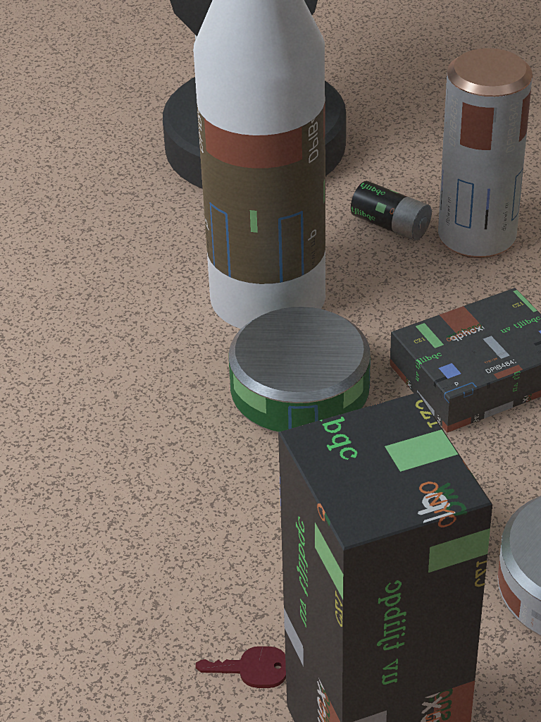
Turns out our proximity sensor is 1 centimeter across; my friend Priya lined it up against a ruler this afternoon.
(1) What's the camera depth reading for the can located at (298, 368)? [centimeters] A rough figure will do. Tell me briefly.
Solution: Around 92 centimeters.
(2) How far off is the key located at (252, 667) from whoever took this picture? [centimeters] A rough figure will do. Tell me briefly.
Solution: Approximately 80 centimeters.
